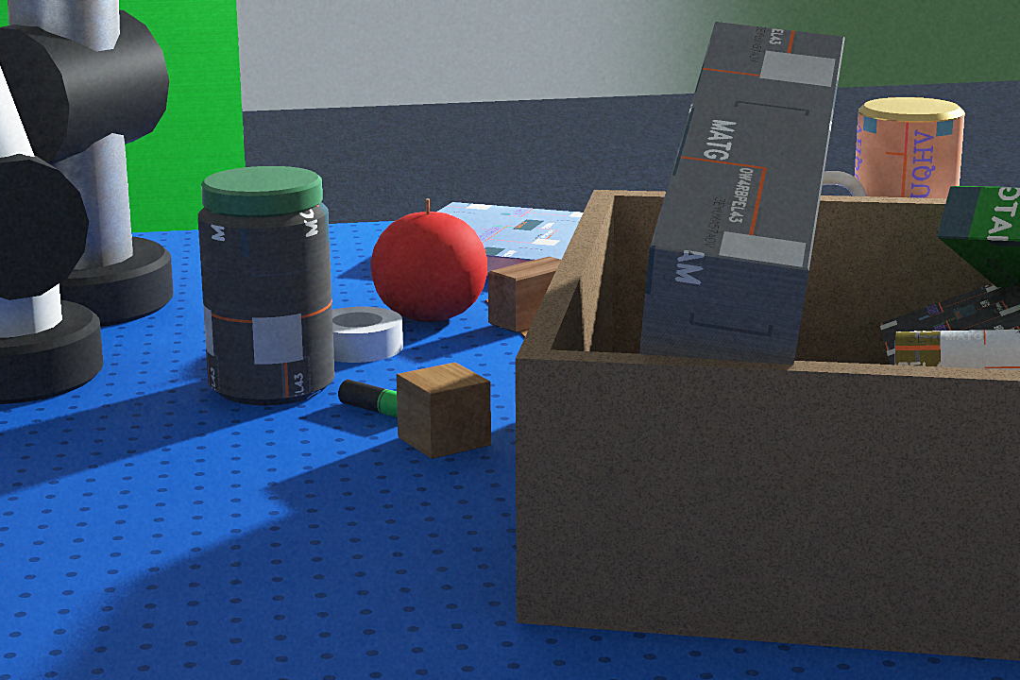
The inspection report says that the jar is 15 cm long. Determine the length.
15 cm.

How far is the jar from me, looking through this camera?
107 cm.

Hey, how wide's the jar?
8 cm.

